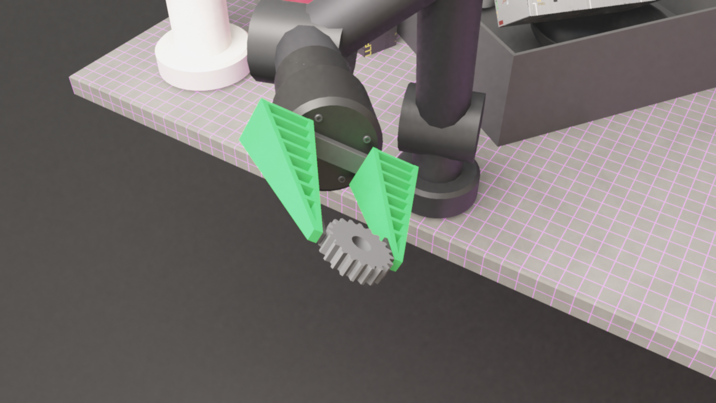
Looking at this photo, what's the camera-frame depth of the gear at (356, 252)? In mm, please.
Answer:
Relative to the camera, the gear at (356, 252) sits at a depth of 336 mm.
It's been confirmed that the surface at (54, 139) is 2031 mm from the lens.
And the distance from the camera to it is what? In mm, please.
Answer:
The z-distance from the camera to the surface at (54, 139) is 2031 mm.
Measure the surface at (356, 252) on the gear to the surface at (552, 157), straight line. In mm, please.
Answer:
The distance from the surface at (356, 252) on the gear to the surface at (552, 157) is 472 mm.
